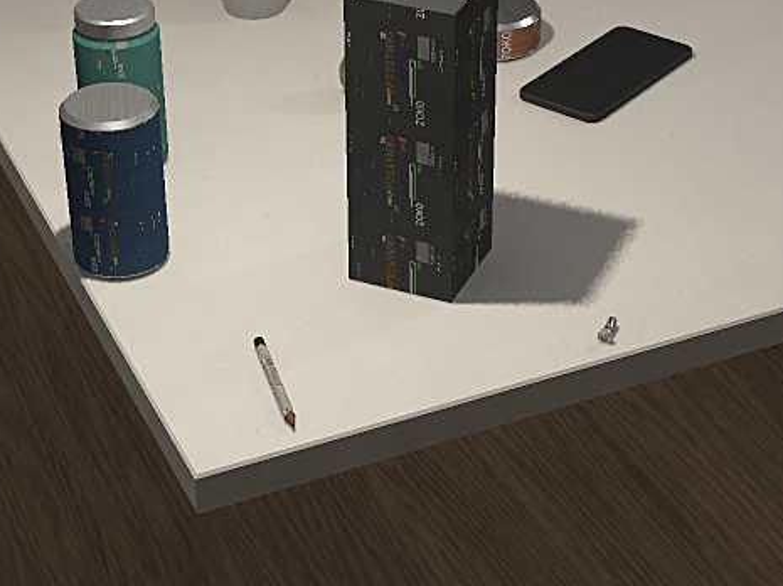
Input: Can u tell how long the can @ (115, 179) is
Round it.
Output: 5 in
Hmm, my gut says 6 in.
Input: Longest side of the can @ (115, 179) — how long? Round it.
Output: 5 in
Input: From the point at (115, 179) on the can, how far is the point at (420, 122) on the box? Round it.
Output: 8 in
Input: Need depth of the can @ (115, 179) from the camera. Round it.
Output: 49 in
